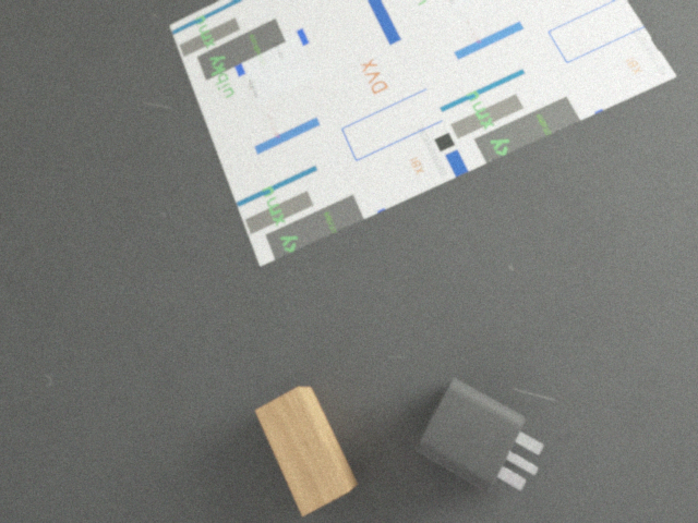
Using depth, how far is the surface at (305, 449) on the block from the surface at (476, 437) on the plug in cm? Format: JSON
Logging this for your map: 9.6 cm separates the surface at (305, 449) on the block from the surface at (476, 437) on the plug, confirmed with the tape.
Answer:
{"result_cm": 9.6}
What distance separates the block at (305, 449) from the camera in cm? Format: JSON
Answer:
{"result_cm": 33.5}
